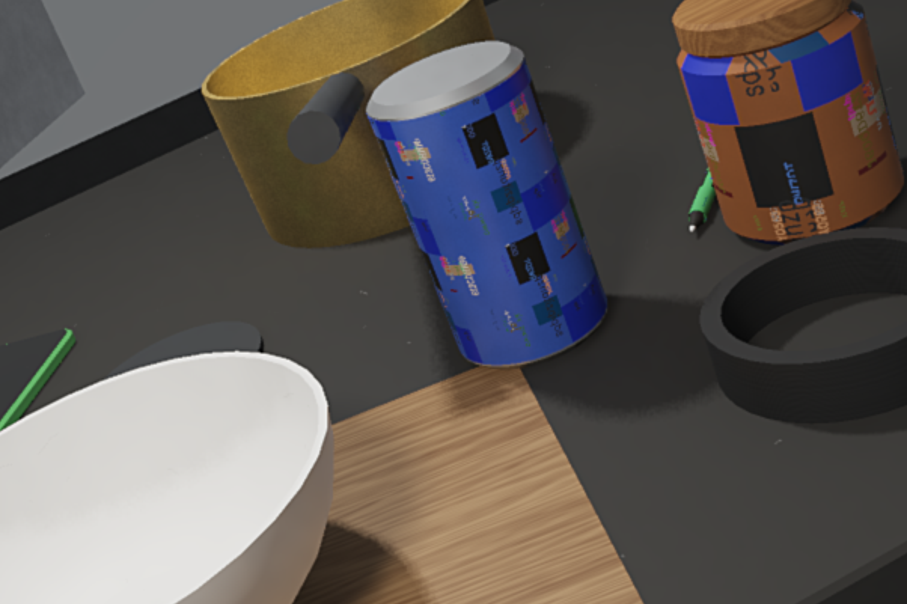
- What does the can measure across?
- It measures about 6.3cm.
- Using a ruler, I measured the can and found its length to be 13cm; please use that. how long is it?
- It's 13cm long.
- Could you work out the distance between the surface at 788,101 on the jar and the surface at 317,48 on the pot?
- Straight line: 38.9cm.
